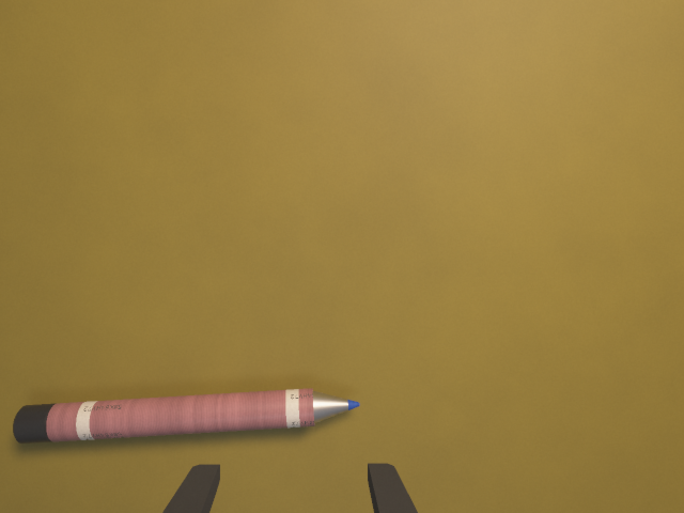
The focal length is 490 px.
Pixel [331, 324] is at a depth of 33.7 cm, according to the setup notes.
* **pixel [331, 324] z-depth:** 33.7 cm
